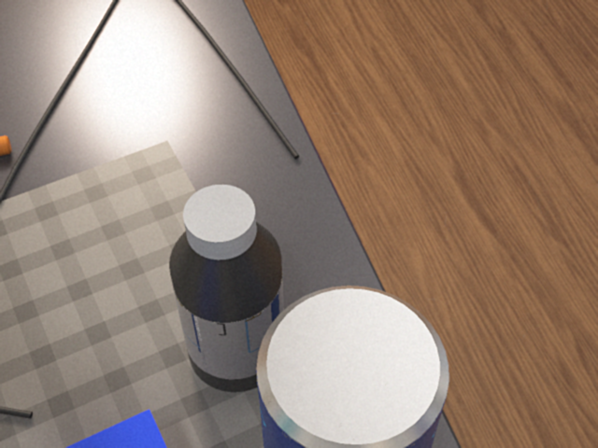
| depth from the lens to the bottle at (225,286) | 38.3 cm |
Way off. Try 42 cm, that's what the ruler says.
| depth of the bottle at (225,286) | 42 cm |
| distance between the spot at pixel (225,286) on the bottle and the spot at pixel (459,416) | 90 cm |
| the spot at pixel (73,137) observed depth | 61.1 cm |
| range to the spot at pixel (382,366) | 37.4 cm |
